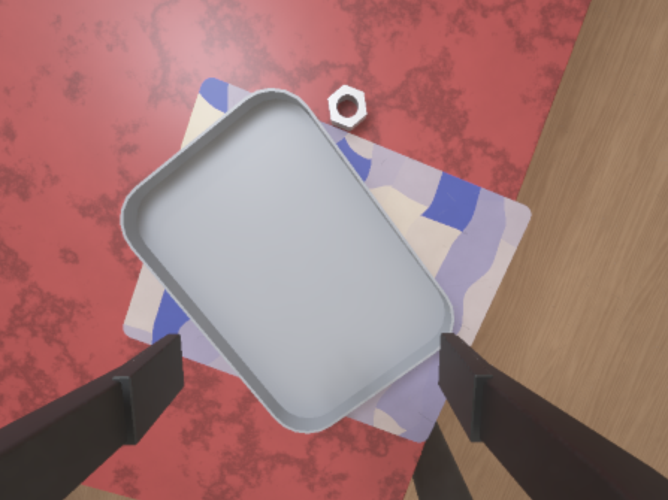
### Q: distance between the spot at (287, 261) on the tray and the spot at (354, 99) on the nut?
approximately 6.5 inches

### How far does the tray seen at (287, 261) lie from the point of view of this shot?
approximately 13.5 inches

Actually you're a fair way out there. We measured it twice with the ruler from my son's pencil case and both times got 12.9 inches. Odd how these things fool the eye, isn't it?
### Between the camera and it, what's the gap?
12.9 inches

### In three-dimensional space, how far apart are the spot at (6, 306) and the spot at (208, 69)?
approximately 11.8 inches

